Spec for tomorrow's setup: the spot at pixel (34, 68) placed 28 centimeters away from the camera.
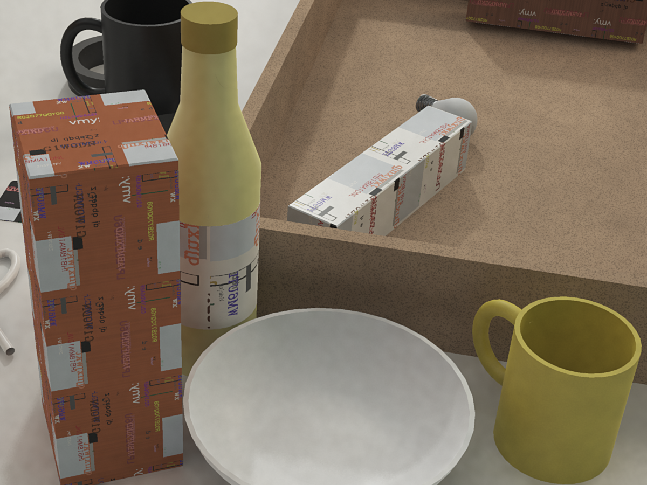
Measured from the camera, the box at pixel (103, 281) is 55 centimeters away.
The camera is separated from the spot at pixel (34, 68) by 103.3 centimeters.
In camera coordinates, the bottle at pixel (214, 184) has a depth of 62.3 centimeters.
